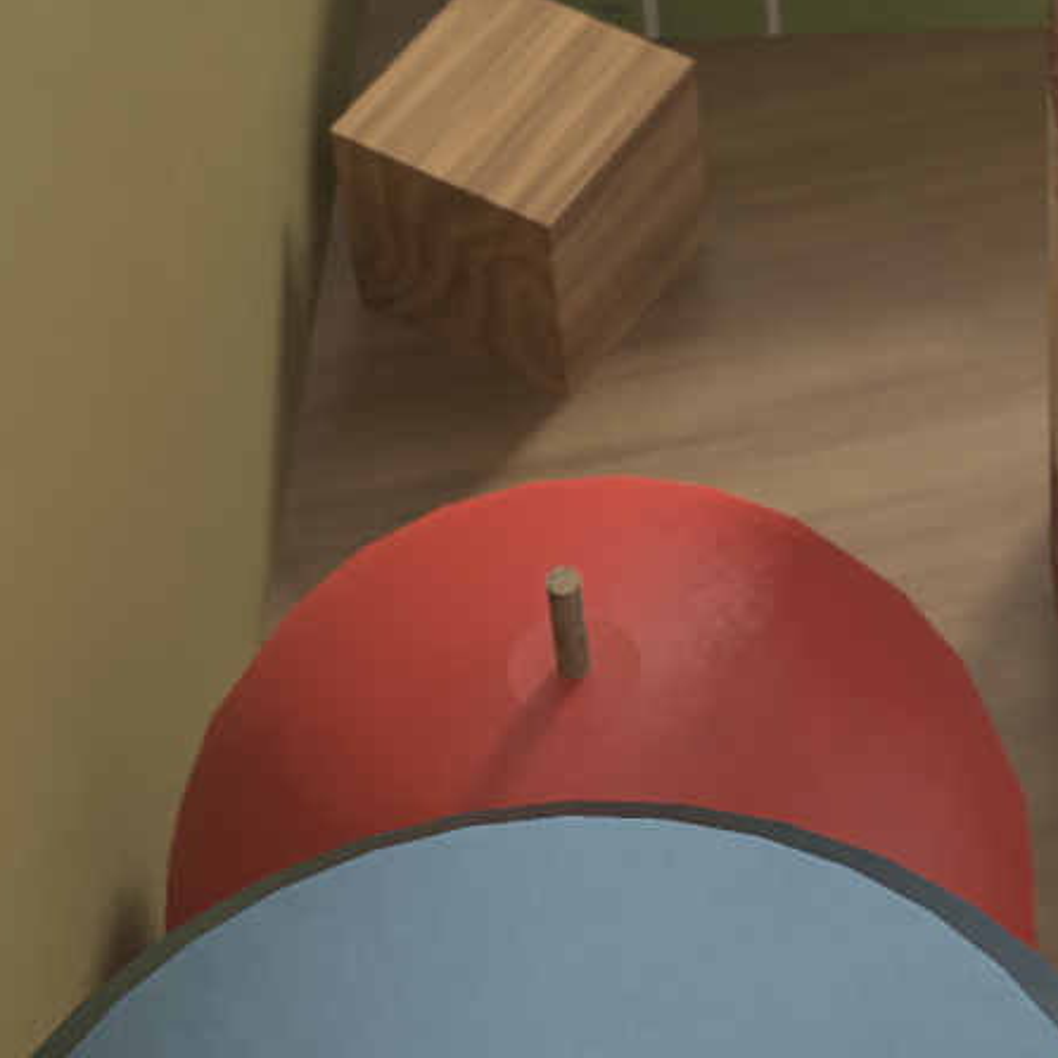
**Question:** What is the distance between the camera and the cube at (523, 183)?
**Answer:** Around 16.6 inches.

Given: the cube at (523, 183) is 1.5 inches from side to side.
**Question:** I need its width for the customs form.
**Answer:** 1.5 inches wide.

